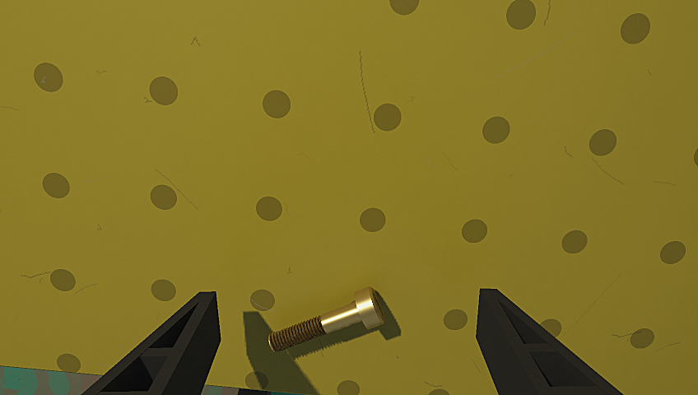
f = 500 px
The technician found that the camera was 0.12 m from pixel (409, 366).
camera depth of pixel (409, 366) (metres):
0.12
